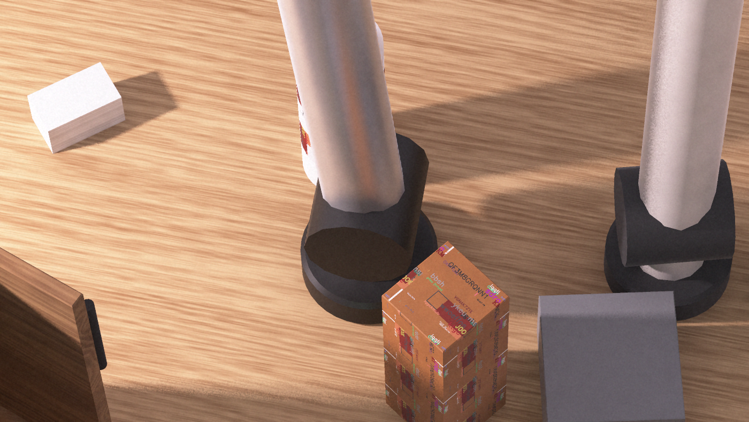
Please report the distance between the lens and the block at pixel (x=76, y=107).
8.6 feet
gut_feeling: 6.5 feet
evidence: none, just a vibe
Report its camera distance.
8.6 feet
